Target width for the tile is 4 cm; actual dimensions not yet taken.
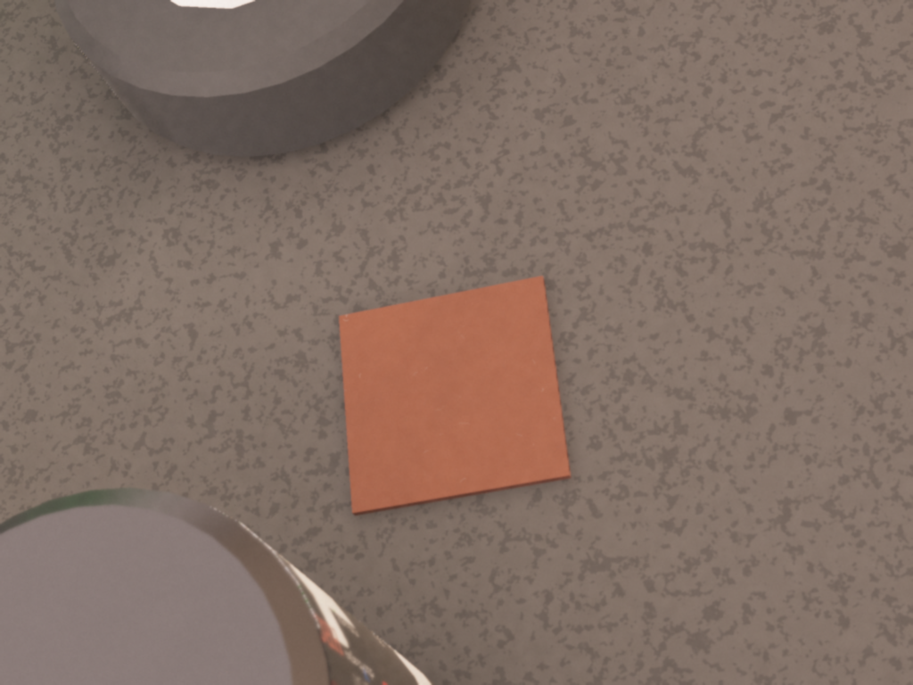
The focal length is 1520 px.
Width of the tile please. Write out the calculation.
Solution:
Distance from the camera ≈ 33.8 cm
Edges: (346, 413), (557, 377)
Apparent size = √((557 - 346)² + (413 - 377)²) = 214 px
Actual size = distance from the camera · apparent size / focal length = 33.8 · 214 / 1520 = 4.8 cm
